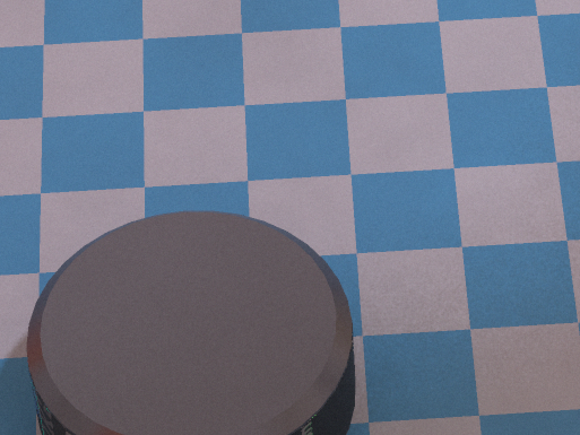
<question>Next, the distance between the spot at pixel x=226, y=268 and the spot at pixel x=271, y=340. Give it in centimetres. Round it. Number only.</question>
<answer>3</answer>
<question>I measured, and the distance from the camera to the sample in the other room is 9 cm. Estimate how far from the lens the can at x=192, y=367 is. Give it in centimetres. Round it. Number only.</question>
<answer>76</answer>
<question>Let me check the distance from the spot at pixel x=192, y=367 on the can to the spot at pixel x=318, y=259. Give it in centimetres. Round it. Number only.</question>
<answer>5</answer>
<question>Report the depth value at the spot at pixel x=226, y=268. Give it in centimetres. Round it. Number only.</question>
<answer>78</answer>
